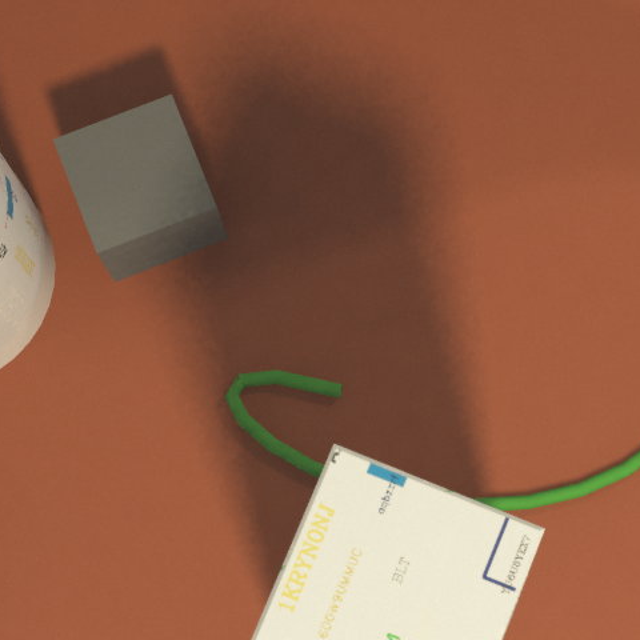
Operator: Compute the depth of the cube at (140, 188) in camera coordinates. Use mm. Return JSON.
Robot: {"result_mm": 548}
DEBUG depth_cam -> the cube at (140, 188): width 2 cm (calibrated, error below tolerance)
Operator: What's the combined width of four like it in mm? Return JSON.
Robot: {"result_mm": 80}
